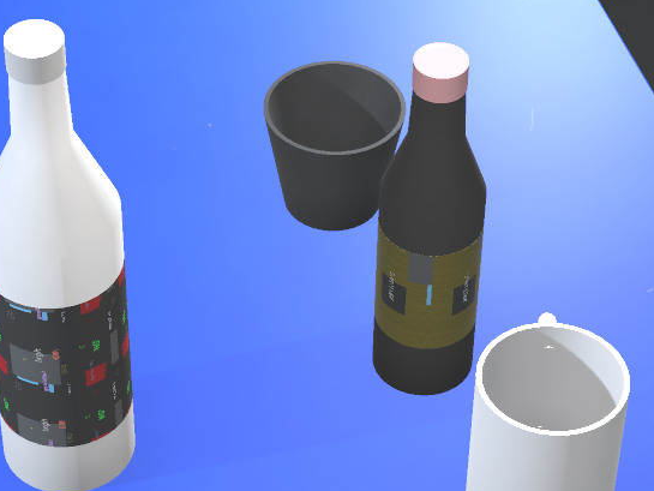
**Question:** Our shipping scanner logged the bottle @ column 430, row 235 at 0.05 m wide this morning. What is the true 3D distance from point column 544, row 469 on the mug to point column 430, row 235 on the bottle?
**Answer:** 0.13 m

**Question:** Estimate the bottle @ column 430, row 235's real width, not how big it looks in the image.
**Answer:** 0.05 m

